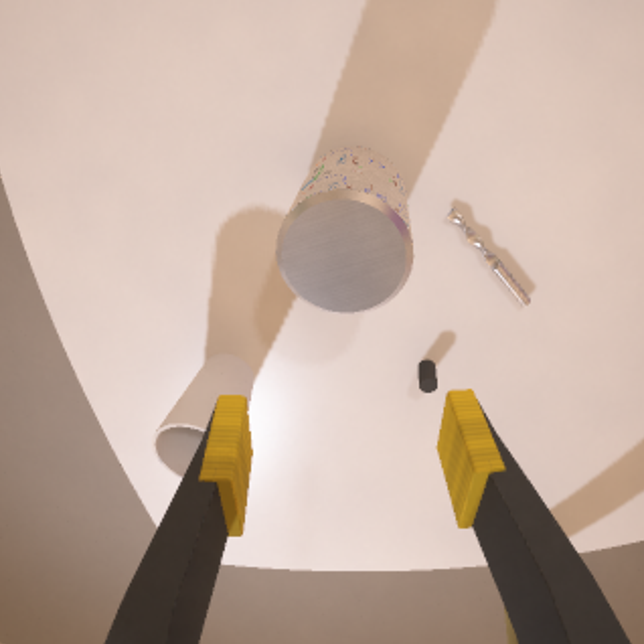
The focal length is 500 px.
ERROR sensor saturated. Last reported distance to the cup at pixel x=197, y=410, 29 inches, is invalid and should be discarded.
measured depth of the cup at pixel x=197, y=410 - 14.5 inches.
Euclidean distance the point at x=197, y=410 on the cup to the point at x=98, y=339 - 6.3 inches.
